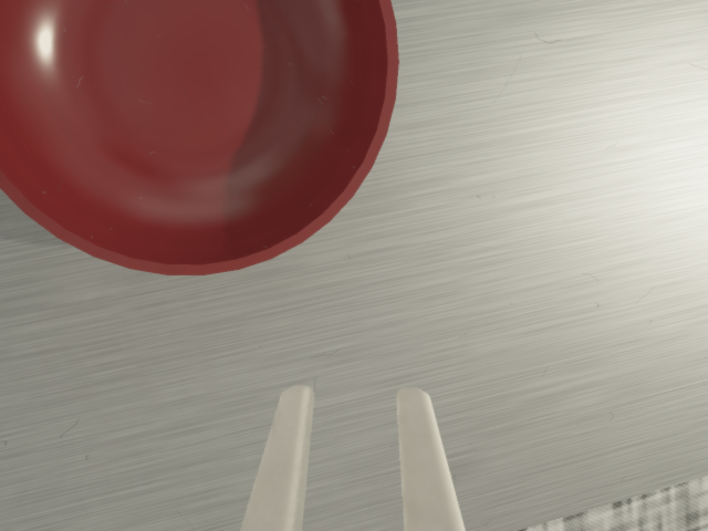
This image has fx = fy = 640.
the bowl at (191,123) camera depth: 181 mm.
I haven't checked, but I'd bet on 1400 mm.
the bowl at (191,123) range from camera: 181 mm.
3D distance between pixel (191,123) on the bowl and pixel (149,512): 132 mm.
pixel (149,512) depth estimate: 217 mm.
